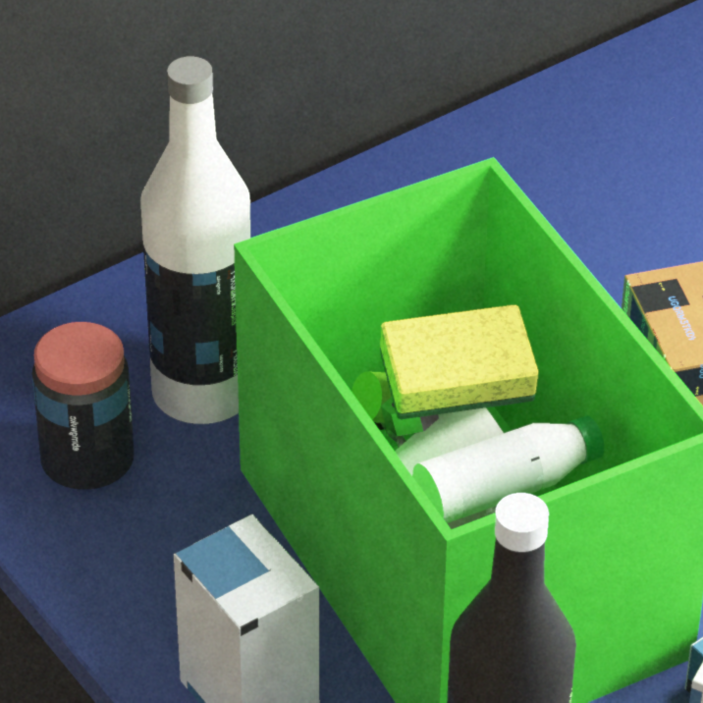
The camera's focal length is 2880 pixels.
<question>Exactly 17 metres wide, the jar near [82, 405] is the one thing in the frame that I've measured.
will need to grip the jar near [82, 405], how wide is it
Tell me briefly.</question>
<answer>It looks closer to 0.07 metres, so I'd double-check that 17 metres.</answer>
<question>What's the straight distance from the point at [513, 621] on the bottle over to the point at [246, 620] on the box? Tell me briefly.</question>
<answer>Looks like 0.21 metres.</answer>
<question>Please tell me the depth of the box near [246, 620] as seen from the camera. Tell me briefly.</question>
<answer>1.81 metres.</answer>
